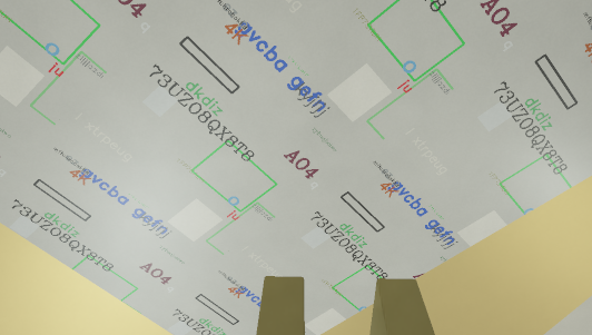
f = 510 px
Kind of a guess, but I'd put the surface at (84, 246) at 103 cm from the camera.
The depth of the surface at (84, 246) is 24 cm.
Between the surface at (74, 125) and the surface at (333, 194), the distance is 11 cm.
